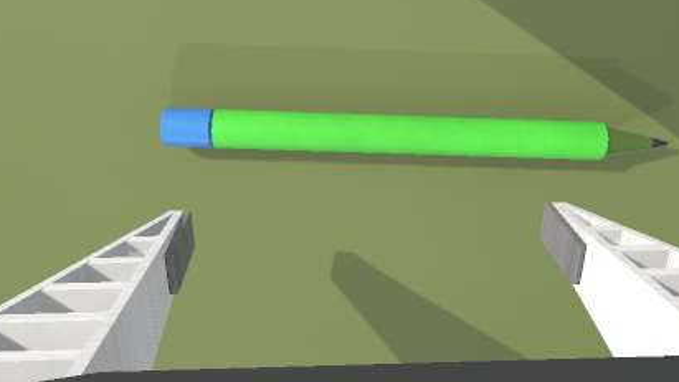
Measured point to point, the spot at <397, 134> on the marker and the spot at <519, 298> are 7.2 centimeters apart.
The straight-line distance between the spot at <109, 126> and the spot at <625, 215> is 16 centimeters.
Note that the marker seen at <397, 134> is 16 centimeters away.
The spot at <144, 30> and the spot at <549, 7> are 11.5 centimeters apart.
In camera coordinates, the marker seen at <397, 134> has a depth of 16 centimeters.
